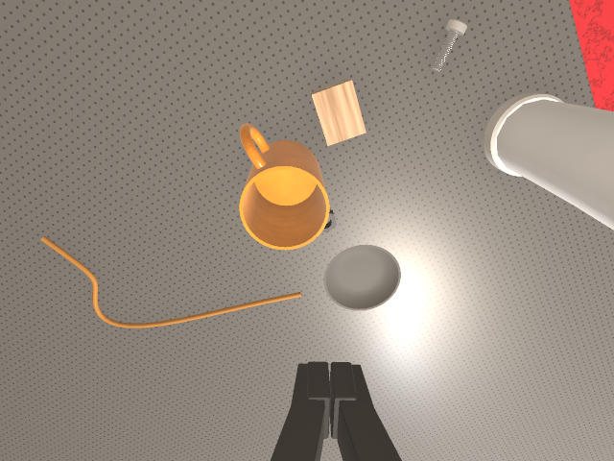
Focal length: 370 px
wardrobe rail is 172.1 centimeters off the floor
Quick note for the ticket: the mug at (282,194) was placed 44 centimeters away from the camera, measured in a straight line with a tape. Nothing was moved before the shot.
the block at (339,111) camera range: 38.1 centimeters
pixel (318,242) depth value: 47.4 centimeters
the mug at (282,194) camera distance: 44 centimeters
